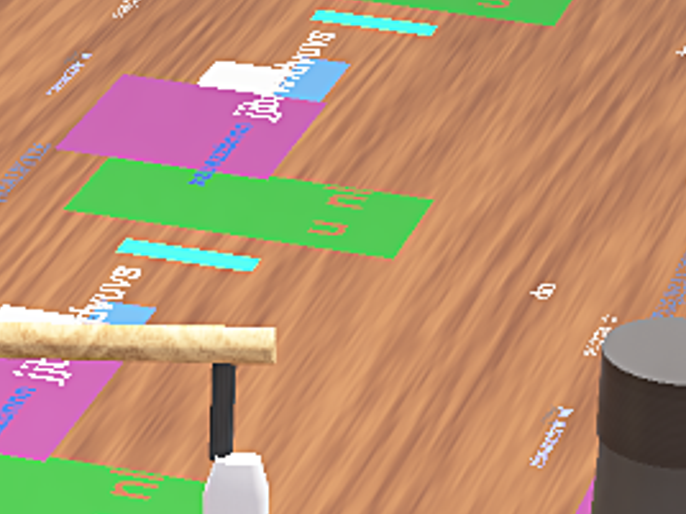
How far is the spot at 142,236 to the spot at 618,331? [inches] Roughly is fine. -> 31 in
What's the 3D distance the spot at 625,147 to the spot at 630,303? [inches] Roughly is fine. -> 6 in
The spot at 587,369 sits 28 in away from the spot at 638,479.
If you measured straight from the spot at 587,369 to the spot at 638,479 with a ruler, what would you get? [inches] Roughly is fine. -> 28 in
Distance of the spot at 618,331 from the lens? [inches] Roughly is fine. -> 33 in
